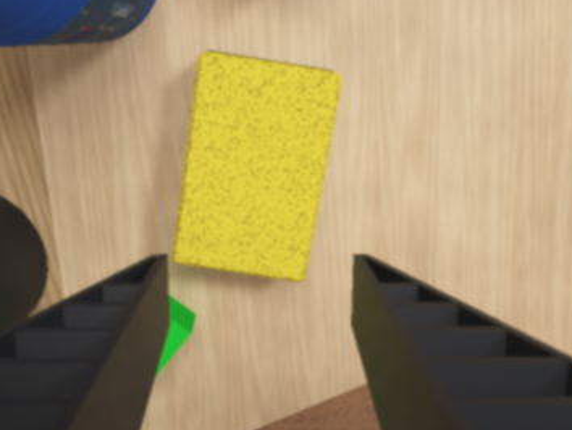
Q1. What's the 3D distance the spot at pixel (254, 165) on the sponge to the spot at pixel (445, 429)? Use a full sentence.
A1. Going straight from the spot at pixel (254, 165) on the sponge to the spot at pixel (445, 429) covers 22.5 cm.

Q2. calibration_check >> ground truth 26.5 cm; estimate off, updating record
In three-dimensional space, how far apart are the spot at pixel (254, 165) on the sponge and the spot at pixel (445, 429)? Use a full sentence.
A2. Between the spot at pixel (254, 165) on the sponge and the spot at pixel (445, 429), the distance is 26.5 cm.

